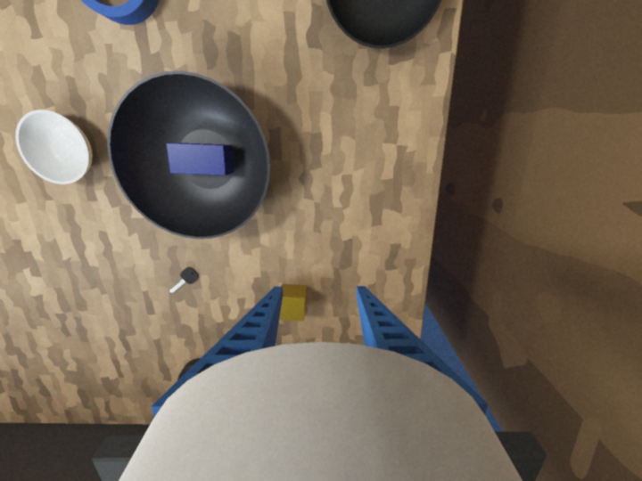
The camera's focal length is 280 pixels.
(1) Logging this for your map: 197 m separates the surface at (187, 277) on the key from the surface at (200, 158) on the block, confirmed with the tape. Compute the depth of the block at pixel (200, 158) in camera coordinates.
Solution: ~359 mm
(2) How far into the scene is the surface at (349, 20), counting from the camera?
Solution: ~330 mm
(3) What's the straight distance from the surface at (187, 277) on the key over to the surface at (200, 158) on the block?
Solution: Roughly 197 mm. The 197 m figure must have the wrong number or unit.
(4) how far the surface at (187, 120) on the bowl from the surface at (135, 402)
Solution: ~534 mm
